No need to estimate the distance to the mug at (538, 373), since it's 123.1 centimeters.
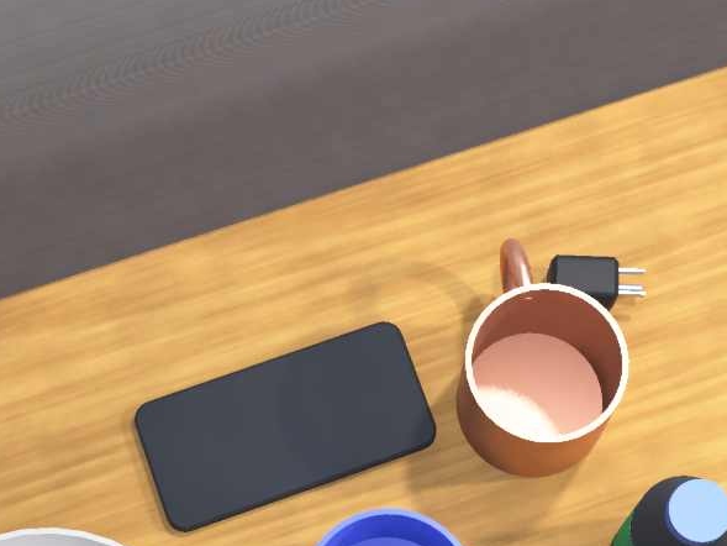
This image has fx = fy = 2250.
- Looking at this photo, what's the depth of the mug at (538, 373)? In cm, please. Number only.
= 123.1
